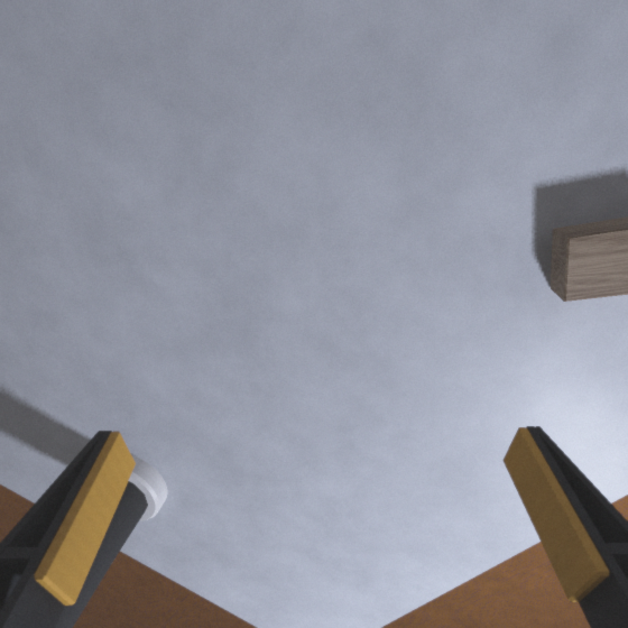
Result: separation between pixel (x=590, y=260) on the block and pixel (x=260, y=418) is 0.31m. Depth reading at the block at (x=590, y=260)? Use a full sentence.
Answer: The block at (x=590, y=260) is at a depth of 0.232m.
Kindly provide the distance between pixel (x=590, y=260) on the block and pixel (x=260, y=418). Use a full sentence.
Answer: Taking depth into account, pixel (x=590, y=260) on the block and pixel (x=260, y=418) are 0.31m apart.
